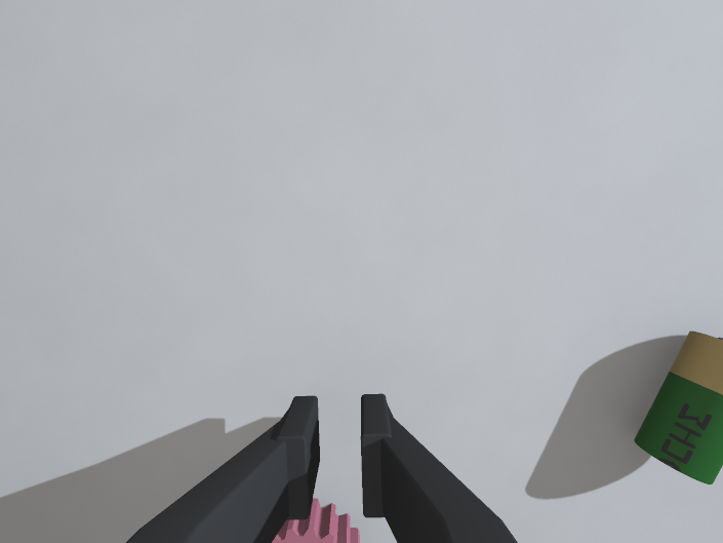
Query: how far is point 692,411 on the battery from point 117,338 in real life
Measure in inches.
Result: 8.7 inches
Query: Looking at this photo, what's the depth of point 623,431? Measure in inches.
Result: 6.6 inches
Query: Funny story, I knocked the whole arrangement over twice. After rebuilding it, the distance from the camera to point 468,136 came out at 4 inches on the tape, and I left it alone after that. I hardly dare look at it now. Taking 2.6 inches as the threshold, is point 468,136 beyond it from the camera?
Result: Yes
